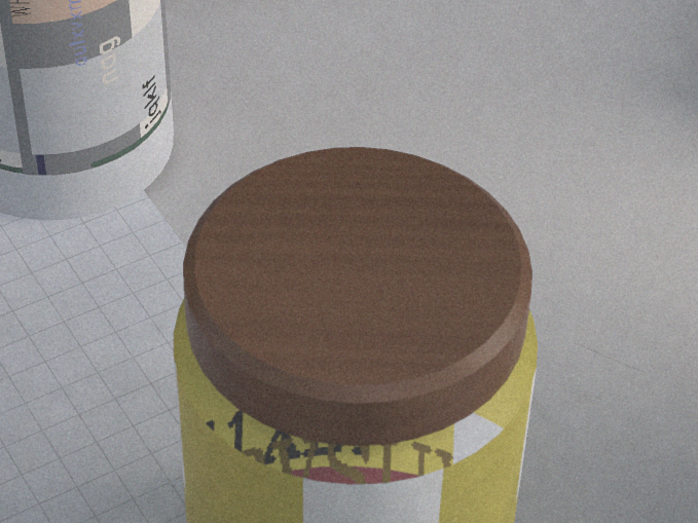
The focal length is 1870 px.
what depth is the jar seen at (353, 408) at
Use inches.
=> 11.6
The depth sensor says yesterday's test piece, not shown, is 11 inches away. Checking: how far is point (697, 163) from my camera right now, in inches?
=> 18.5
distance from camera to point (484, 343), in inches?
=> 11.8
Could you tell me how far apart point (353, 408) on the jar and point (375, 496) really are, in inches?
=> 0.8
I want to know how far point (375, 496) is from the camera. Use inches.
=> 12.1
